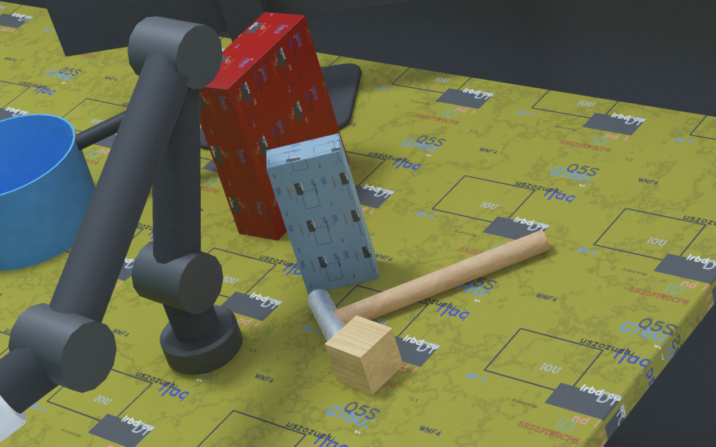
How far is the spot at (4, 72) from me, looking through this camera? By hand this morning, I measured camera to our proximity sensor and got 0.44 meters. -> approx. 2.77 meters
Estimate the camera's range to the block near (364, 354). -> approx. 1.87 meters
